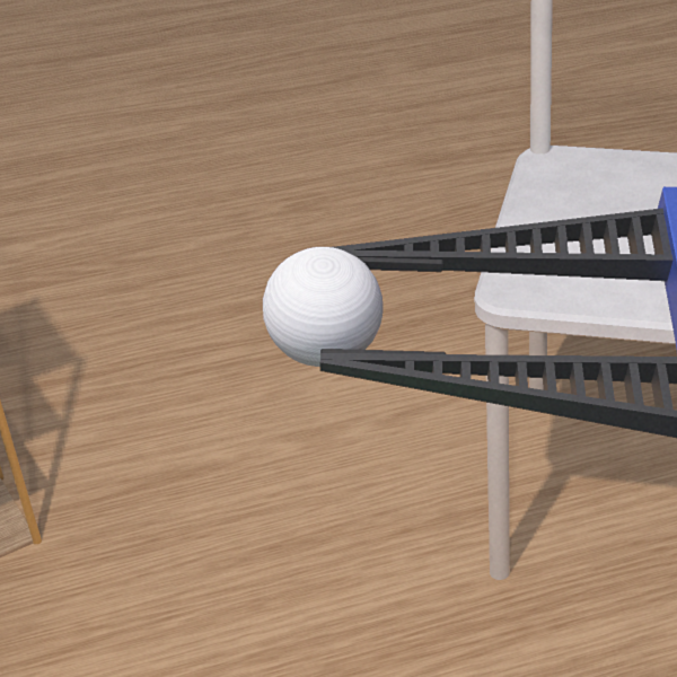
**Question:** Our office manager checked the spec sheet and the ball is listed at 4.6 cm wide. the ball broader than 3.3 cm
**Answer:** yes

